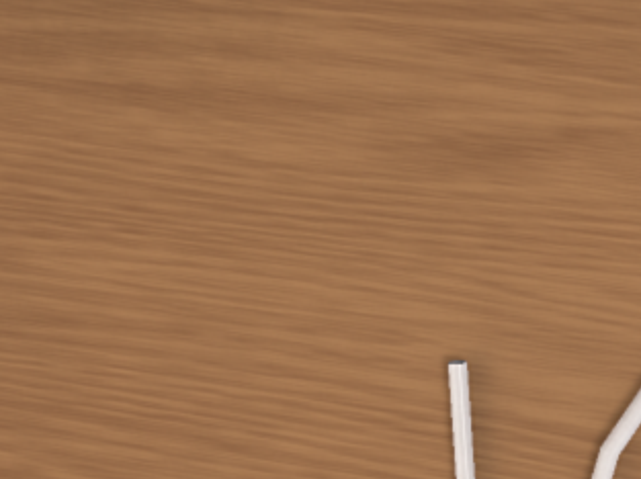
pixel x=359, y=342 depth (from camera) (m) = 0.33
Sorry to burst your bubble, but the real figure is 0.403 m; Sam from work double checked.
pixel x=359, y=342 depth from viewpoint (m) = 0.403
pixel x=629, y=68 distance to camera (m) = 0.378
